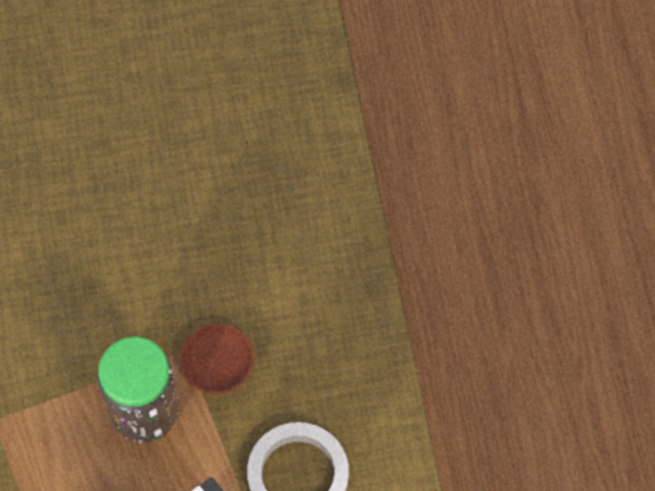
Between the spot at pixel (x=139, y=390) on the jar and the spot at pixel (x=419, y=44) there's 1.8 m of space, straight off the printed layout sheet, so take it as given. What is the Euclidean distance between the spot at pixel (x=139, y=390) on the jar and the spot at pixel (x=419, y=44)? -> 1.8 m
